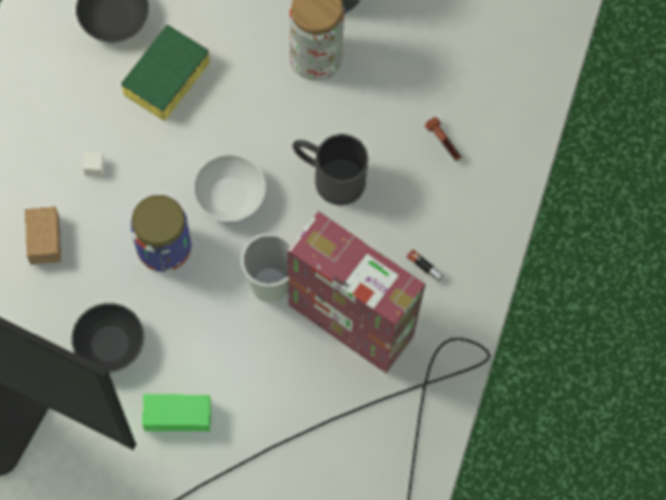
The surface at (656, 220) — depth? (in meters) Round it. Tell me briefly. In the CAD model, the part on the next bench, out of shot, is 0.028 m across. Estimated at 3 m.
